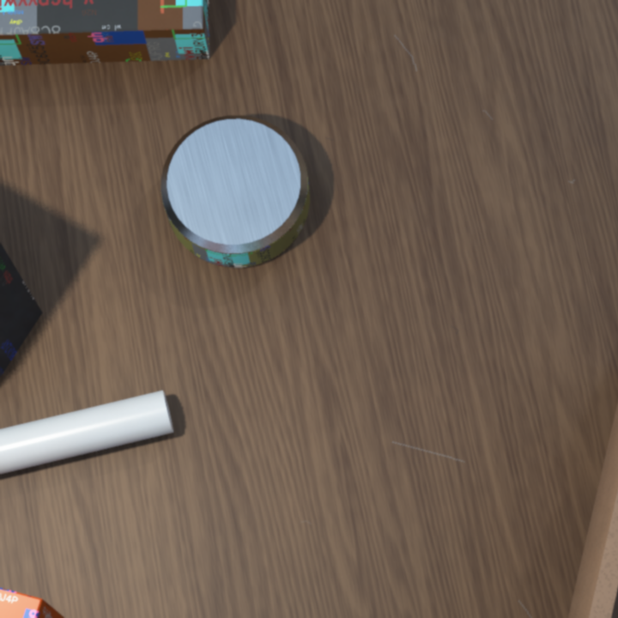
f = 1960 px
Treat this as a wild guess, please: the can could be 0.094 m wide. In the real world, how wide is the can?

0.084 m

